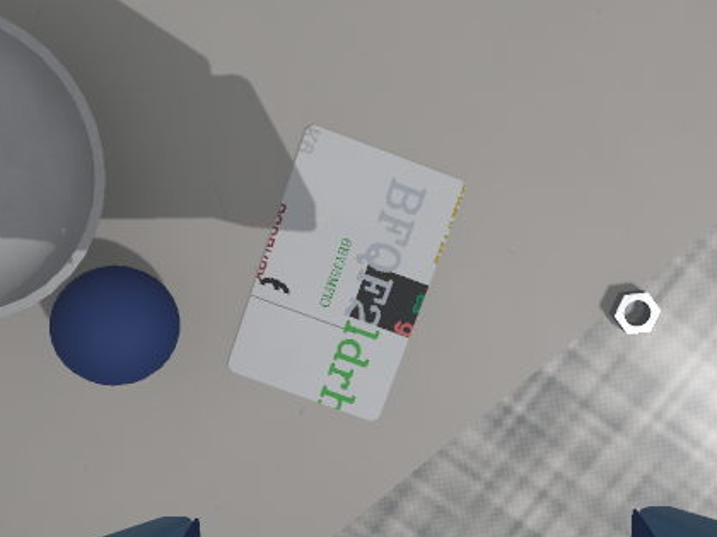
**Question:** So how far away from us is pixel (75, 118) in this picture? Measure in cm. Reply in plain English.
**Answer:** I'd say 21.7 centimeters.

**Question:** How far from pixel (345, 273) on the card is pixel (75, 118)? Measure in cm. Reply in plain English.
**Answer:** They're about 9.3 centimeters apart.

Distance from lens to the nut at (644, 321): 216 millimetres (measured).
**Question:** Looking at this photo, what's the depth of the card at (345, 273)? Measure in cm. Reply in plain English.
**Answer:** 22.7 centimeters from the camera.

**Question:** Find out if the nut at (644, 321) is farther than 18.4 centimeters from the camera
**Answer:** Yep.

